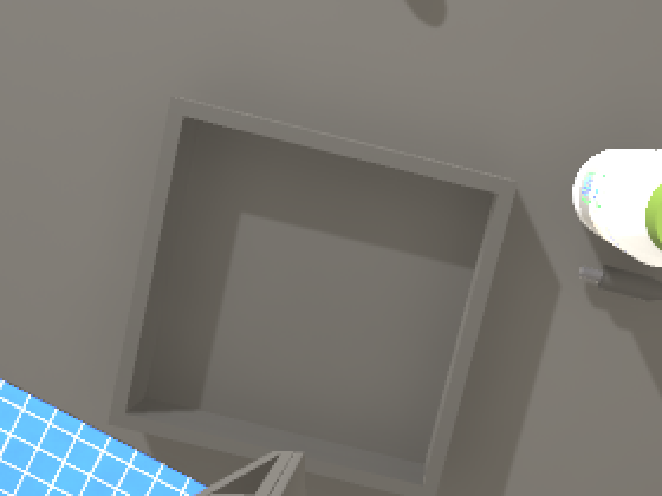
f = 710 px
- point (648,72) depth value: 310 mm
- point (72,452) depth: 1393 mm
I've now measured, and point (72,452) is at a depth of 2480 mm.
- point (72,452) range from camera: 2480 mm
